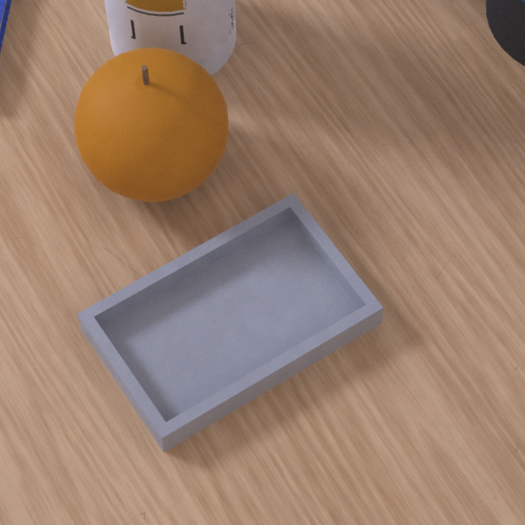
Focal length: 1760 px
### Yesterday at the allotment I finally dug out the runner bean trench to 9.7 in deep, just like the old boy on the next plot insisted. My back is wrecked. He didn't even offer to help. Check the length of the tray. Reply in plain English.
The longest visible dimension of the tray is 4.1 in.

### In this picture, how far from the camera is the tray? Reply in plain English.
Seen from the camera, the tray lies at a depth of 27.7 in.

